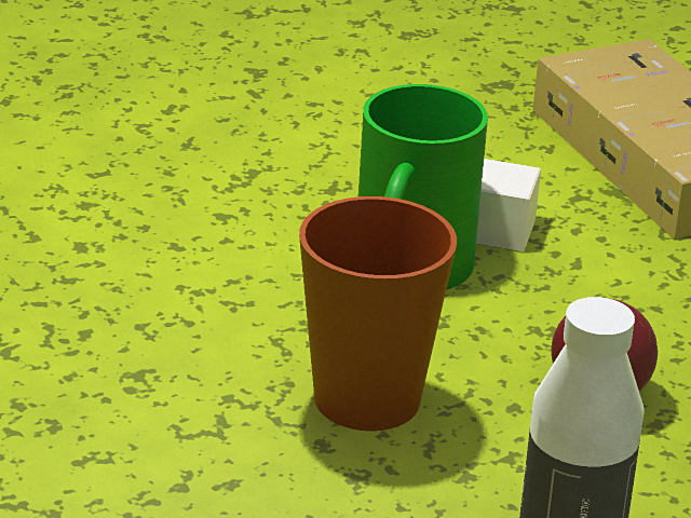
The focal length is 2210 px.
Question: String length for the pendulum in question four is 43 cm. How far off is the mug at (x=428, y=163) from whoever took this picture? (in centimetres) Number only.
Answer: 122.8

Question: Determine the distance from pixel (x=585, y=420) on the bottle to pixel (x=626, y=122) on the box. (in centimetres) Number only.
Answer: 44

